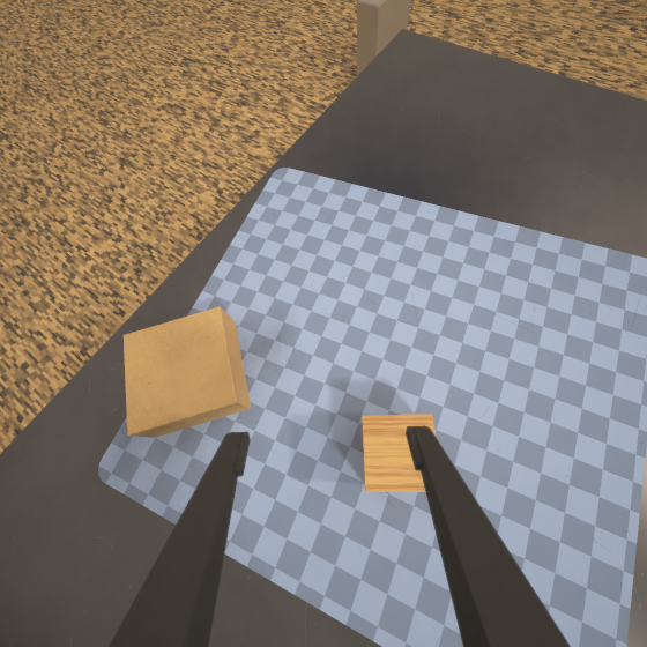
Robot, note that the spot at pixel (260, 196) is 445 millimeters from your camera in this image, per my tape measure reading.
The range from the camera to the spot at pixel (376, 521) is 293 millimeters.
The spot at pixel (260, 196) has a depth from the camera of 445 millimeters.
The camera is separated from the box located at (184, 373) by 313 millimeters.
